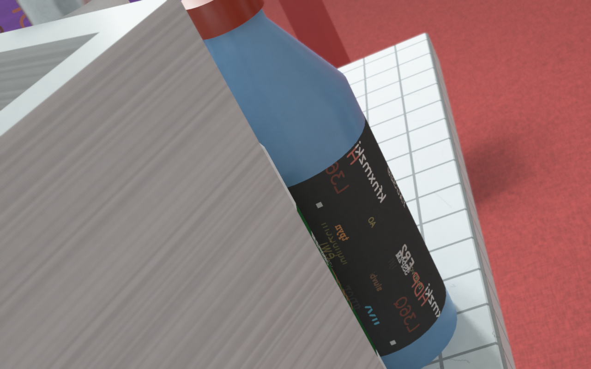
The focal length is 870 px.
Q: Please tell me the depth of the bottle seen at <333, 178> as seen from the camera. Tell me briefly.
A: It's 33.8 centimetres away.
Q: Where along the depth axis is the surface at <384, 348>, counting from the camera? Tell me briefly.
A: Estimated at 37.8 centimetres.
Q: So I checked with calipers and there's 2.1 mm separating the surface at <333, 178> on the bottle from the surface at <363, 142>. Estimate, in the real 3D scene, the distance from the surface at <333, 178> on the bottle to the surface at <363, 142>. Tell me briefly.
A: About 2.1 centimetres, going by the photo. Is 2.1 mm a typo?
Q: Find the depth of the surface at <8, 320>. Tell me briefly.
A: About 16.4 centimetres from the camera.
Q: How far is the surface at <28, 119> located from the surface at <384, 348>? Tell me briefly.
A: Estimated: 24.4 centimetres.
